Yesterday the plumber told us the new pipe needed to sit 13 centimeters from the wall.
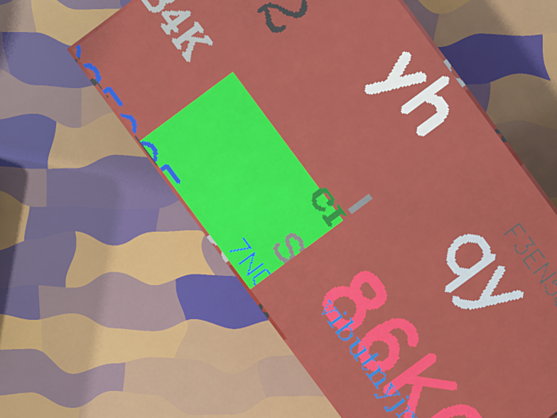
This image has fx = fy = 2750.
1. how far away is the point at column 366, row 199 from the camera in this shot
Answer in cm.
54.3 centimeters from the camera.
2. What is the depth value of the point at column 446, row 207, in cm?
The depth is 54.2 centimeters.
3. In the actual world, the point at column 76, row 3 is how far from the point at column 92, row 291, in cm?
Roughly 6.5 centimeters in a straight line.
